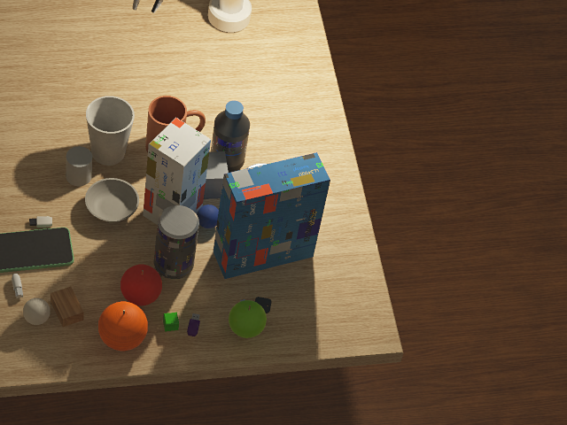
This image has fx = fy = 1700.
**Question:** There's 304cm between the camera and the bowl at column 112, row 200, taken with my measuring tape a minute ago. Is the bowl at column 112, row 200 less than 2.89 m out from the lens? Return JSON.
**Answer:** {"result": false}

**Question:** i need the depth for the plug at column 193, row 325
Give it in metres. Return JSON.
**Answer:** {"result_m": 2.9}

